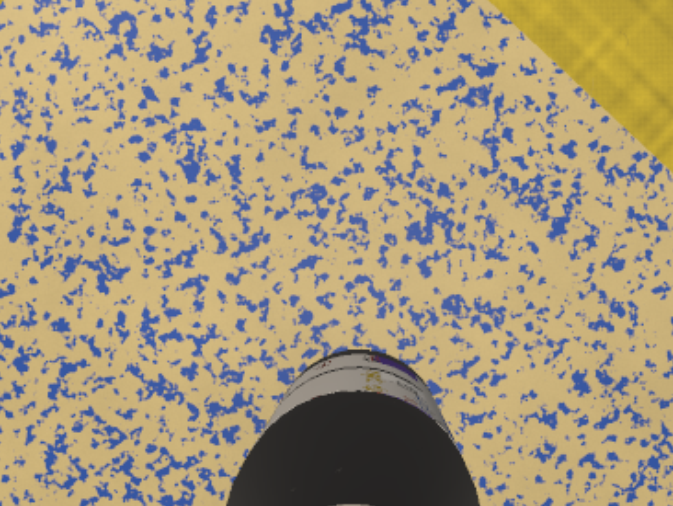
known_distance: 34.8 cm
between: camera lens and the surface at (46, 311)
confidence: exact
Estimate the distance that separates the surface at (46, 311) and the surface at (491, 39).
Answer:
22.2 cm
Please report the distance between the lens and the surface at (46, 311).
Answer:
34.8 cm
